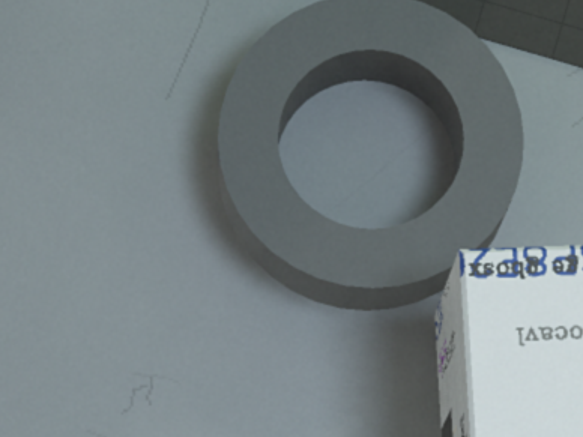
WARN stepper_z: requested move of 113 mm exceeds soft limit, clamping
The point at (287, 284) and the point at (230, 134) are 30 mm apart.
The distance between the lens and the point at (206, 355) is 487 mm.
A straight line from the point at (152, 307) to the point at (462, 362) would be 71 mm long.
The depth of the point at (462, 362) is 441 mm.
